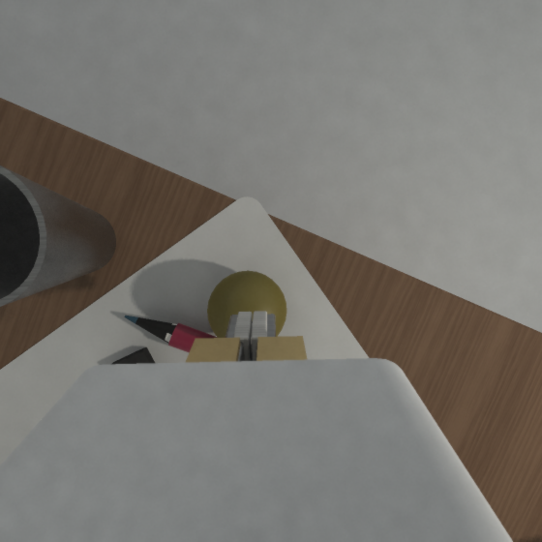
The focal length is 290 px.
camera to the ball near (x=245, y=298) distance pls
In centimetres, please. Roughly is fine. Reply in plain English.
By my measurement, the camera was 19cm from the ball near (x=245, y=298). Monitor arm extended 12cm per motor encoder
That's 19cm.
